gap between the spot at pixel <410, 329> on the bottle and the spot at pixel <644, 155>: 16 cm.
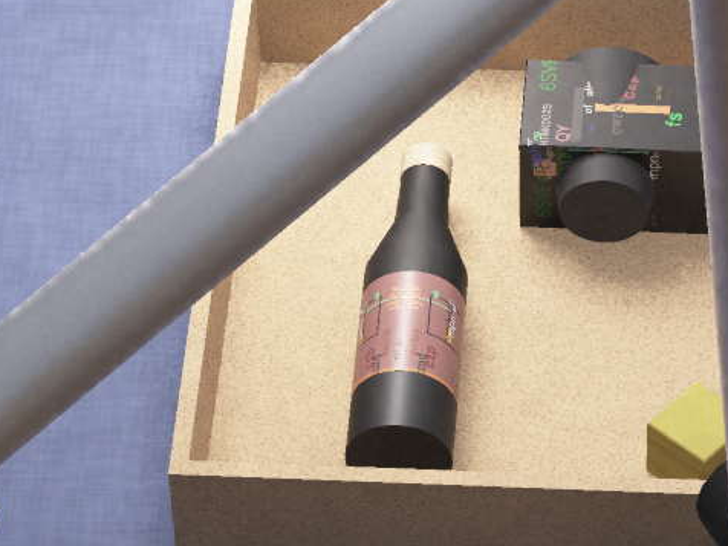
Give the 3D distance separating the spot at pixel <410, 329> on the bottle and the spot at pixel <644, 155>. 16 cm
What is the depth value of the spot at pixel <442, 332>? approximately 216 cm
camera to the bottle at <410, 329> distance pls approximately 215 cm
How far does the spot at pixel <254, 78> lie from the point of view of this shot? approximately 233 cm
